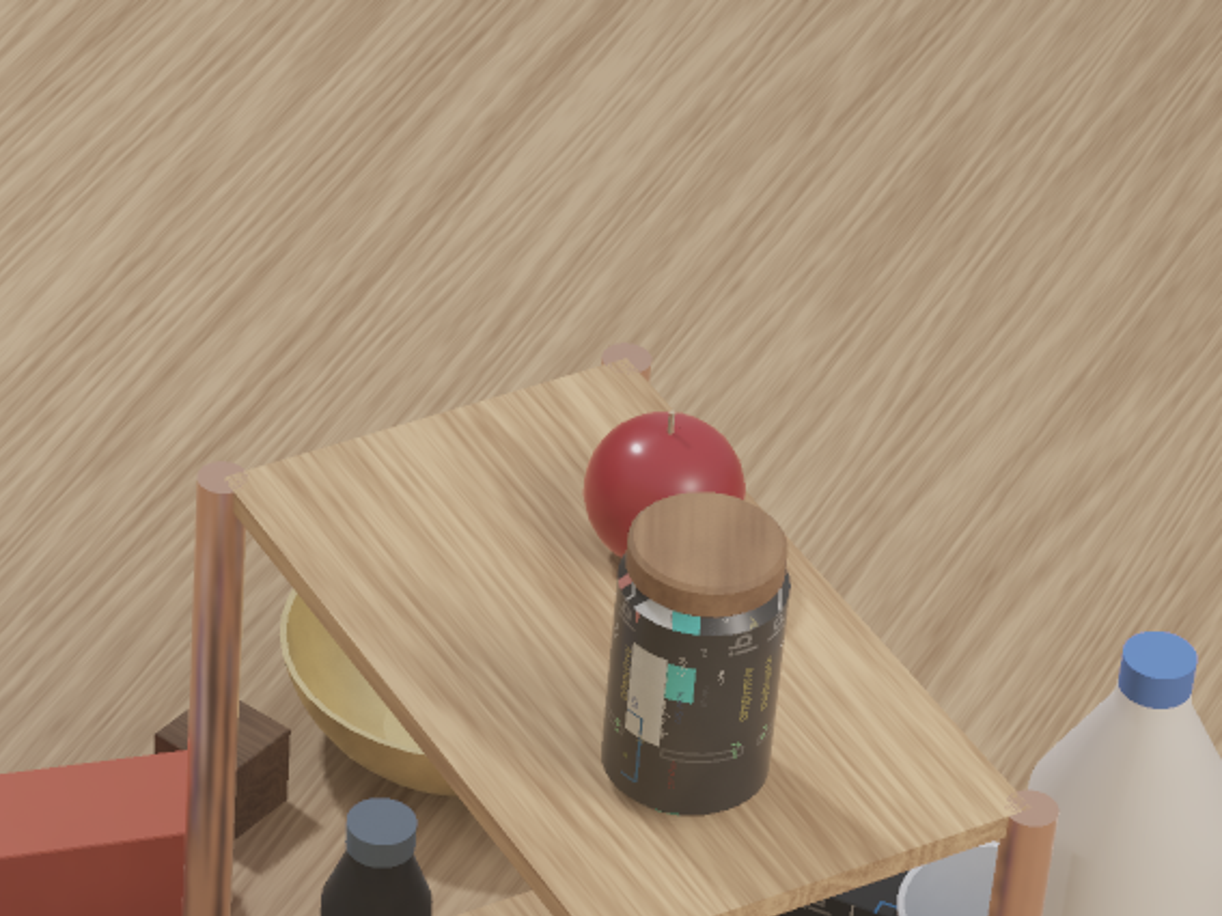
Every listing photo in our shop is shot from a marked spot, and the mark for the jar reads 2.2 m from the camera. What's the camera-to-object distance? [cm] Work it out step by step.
Distance from the camera = 220.0 cm (as stated)
There's nothing to calculate: the depth is 220.0 cm.
